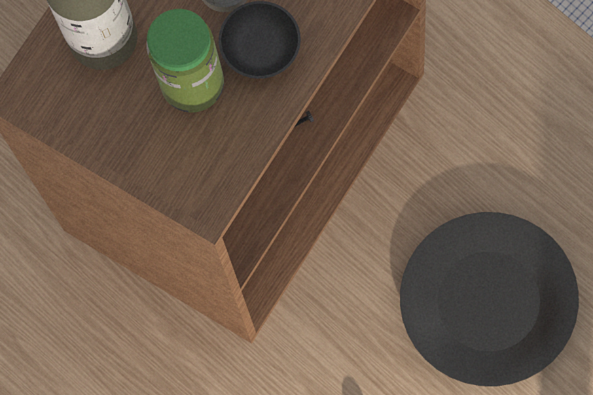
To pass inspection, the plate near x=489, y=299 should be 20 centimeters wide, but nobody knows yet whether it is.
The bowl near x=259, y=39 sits 220 centimeters from the camera.
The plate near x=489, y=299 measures 24 centimeters across.
